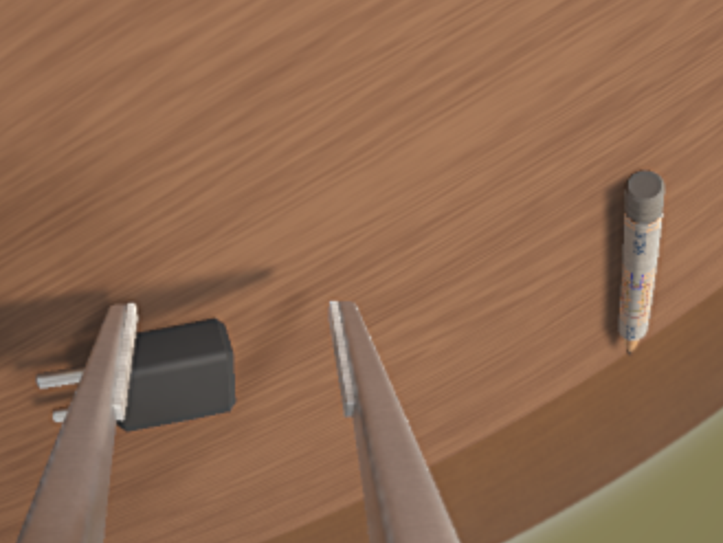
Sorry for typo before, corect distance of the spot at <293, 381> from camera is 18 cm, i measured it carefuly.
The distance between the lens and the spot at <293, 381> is 18 cm.
